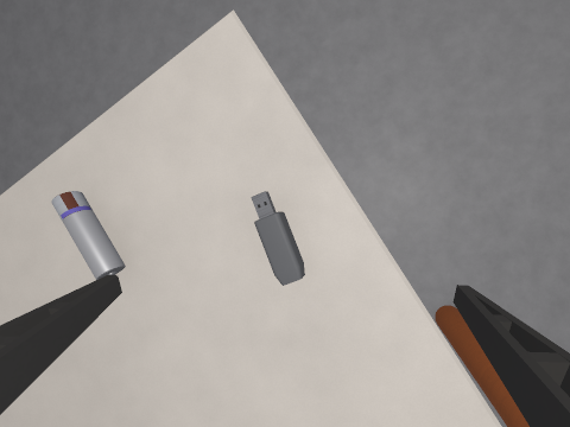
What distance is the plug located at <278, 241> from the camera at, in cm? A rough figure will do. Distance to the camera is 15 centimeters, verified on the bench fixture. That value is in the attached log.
15 centimeters

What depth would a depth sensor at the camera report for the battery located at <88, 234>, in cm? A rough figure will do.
18 centimeters

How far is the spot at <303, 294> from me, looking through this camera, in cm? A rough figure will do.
16 centimeters

